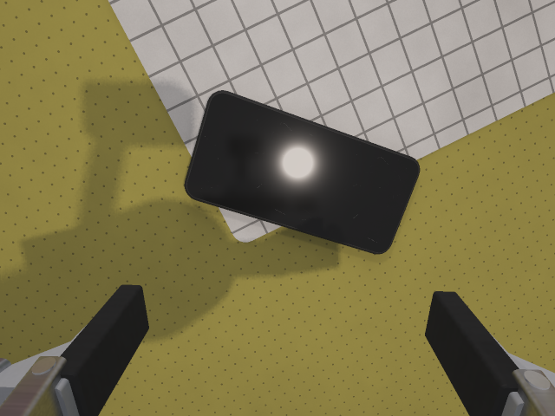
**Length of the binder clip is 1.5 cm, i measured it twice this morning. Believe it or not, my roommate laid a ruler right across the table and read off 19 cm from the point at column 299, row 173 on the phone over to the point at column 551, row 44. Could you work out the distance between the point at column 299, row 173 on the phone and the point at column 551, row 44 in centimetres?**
19

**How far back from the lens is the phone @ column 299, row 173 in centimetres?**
20.4

